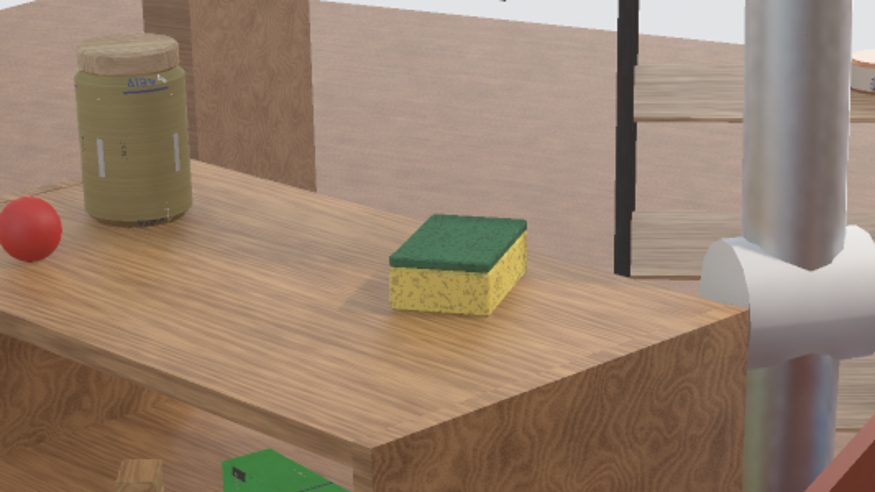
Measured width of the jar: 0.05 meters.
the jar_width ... 0.05 meters
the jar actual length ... 0.09 meters
